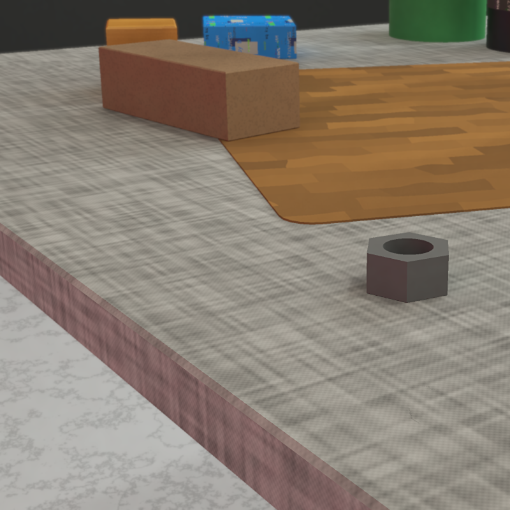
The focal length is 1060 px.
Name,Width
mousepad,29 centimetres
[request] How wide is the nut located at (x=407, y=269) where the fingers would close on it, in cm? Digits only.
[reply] 3.2
